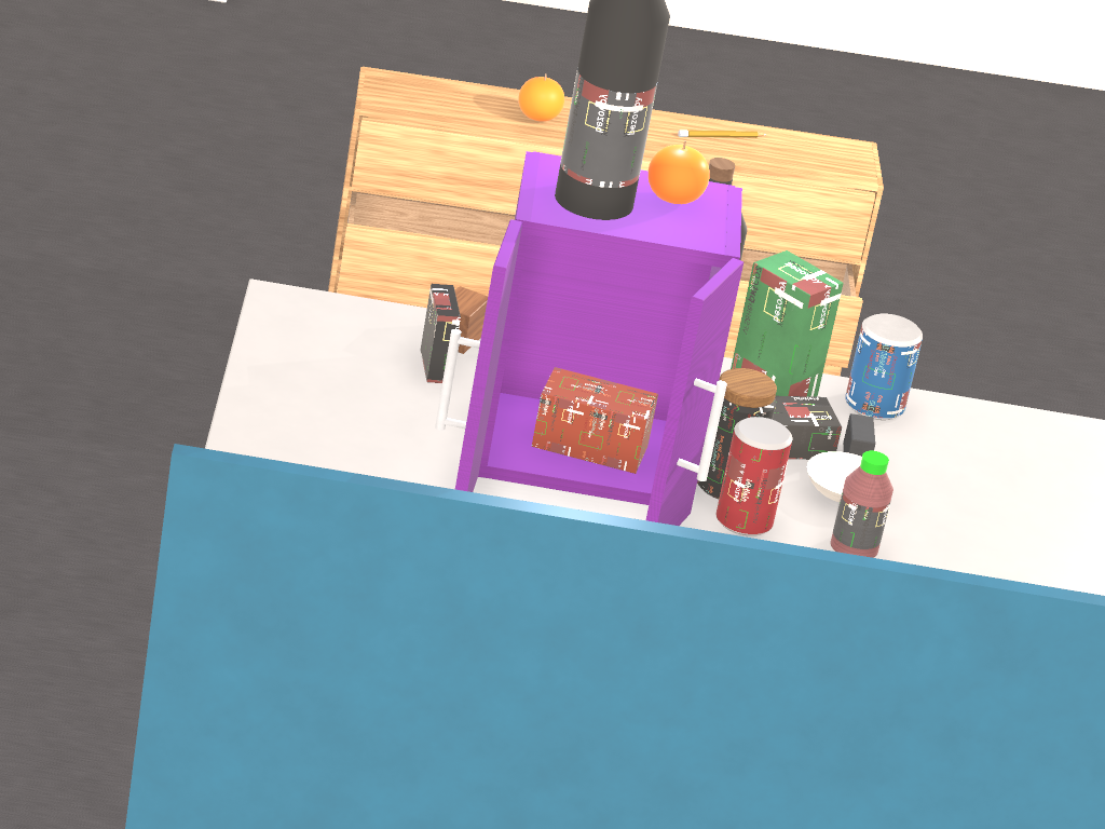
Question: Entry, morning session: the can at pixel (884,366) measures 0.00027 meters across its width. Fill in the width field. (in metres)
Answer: It looks closer to 0.07 meters, so I'd double-check that 0.00027 meters.

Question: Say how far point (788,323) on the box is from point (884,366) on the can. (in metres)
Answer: 0.15 meters

